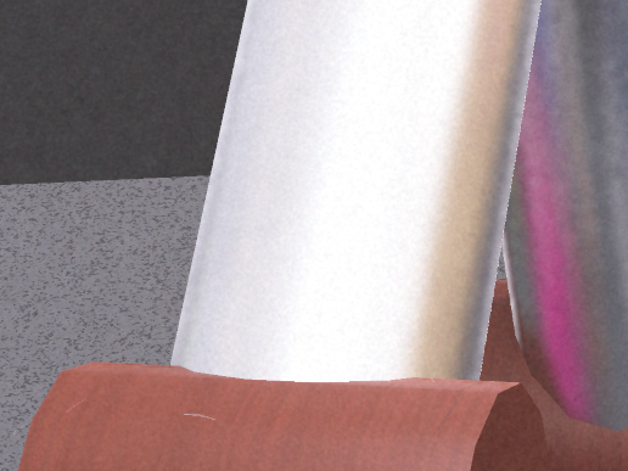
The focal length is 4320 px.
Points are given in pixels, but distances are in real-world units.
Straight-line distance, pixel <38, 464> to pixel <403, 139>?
The distance is about 4.5 inches.
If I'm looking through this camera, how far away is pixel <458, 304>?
It's roughly 37 inches from the lens.
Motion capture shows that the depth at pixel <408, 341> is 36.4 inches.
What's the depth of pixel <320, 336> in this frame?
It's 36.1 inches away.
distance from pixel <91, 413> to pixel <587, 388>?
I get 15.6 inches.
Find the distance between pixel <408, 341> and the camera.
36.4 inches from the camera.
